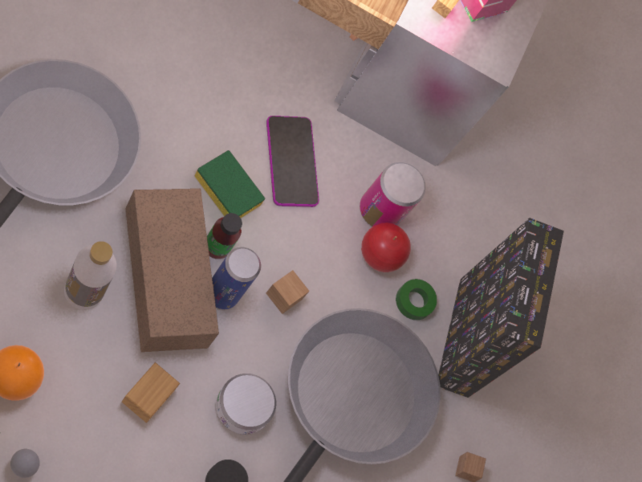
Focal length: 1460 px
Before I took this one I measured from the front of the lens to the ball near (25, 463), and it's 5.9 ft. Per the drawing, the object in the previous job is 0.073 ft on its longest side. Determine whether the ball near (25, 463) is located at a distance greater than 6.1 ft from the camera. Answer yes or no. no
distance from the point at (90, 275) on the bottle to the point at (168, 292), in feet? 0.4 ft
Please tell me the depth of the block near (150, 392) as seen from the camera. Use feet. 6.2 ft
